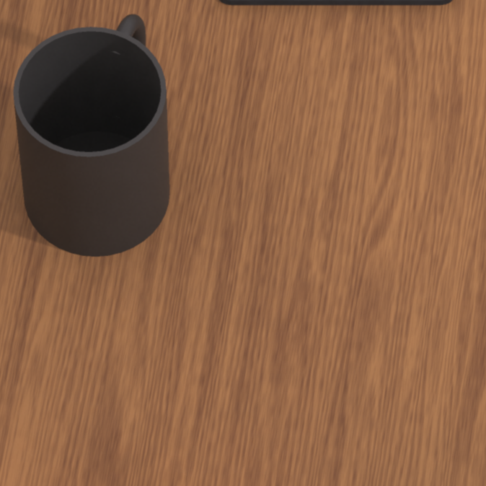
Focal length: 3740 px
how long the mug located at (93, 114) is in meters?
approximately 0.14 m
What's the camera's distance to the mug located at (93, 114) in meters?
approximately 2.22 m
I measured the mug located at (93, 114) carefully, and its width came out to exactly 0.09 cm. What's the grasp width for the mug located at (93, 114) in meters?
I think there's been a mix-up: it looks like 0.09 m, not 0.09 cm.
